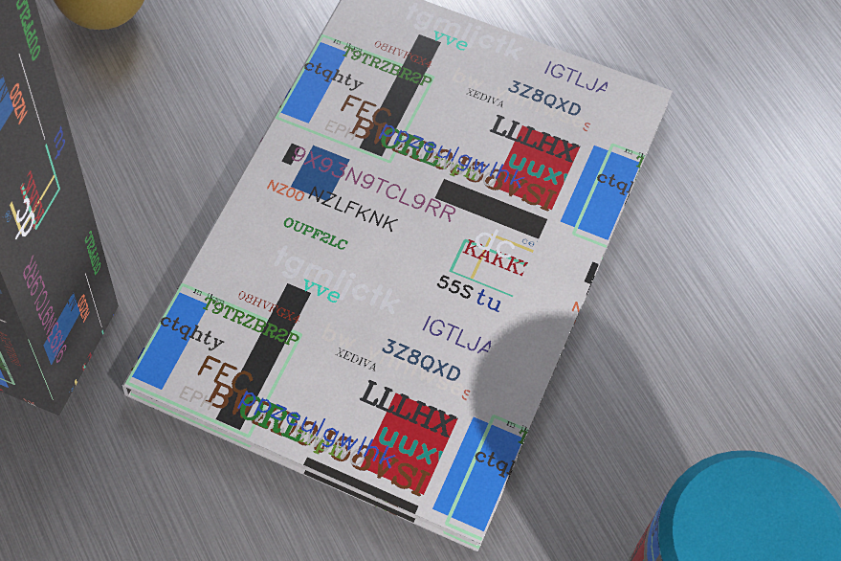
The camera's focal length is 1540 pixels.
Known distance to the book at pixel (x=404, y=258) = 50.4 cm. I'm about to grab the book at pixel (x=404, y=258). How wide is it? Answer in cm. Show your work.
Depth ≈ 50.4 cm, as given
Endpoints: (239, 178), (574, 321)
Apparent span = √((574 − 239)² + (321 − 178)²) = 364 px
True span = depth × apparent span / focal length = 50.4 × 364 / 1540 = 11.9 cm
